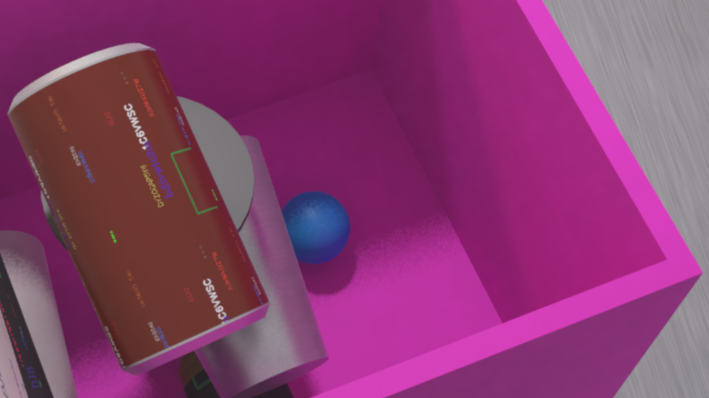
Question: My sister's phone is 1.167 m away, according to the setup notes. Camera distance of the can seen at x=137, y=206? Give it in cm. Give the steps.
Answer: Actual size ≈ 12.1 cm
Edges: (72, 62), (200, 347)
Size in the image = √((200 − 72)² + (347 − 62)²) = 312 px
Focal length ≈ 1420 px
Depth = focal length × actual size ÷ size in the image = 1420 × 12.1 ÷ 312 = 55.1 cm
